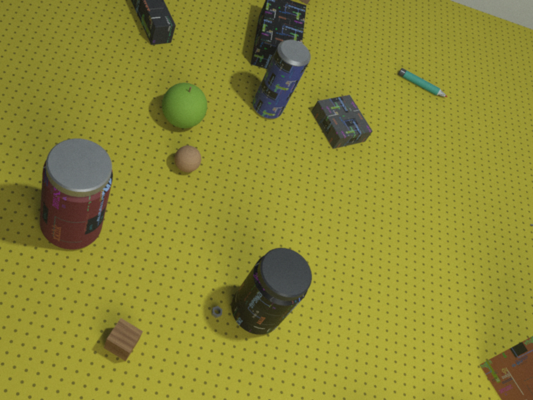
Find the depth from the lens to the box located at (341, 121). 1065 mm.
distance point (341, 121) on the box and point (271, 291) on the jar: 412 mm.
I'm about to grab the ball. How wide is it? 38 mm.
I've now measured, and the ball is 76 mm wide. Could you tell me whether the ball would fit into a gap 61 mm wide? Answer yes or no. No.
